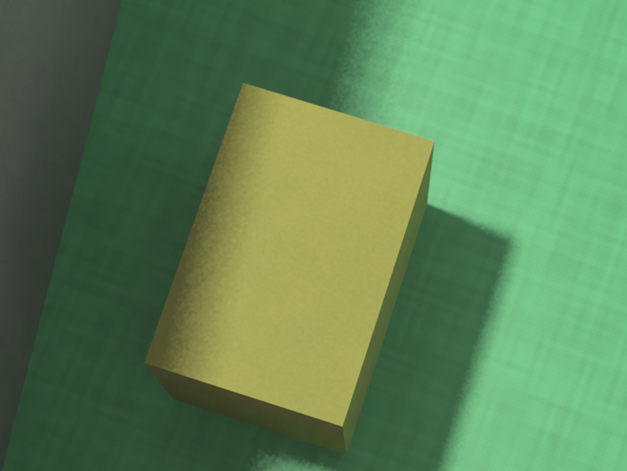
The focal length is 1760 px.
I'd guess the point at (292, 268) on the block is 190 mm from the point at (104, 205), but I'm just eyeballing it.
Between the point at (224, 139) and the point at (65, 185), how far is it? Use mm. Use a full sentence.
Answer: In the real scene, the point at (65, 185) and the point at (224, 139) are separated by 59 mm, point to point.
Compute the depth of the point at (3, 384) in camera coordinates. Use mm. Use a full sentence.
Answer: The point at (3, 384) has a depth from the camera of 391 mm.
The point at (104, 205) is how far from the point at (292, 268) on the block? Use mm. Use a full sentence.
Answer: The segment joining the point at (292, 268) on the block and the point at (104, 205) has a length of 76 mm.
